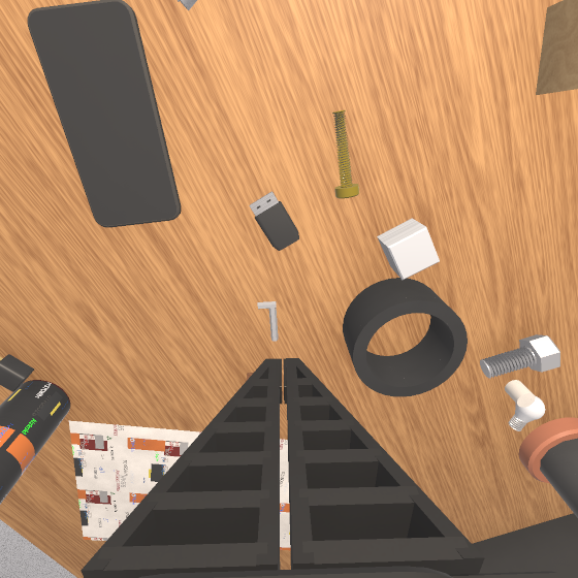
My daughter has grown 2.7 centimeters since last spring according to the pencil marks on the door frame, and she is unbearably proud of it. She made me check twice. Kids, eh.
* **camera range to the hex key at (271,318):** 32.4 centimeters
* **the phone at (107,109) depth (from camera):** 24.6 centimeters
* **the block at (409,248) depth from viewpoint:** 27.2 centimeters
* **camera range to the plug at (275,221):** 28.3 centimeters
